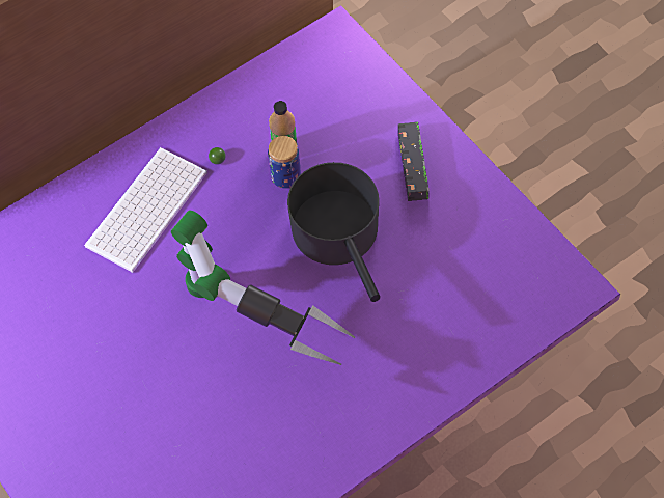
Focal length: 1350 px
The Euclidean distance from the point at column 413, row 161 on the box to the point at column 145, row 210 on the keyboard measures 2 feet.
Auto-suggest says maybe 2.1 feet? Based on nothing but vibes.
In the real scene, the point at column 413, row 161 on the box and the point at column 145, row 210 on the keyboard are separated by 2 feet, point to point.
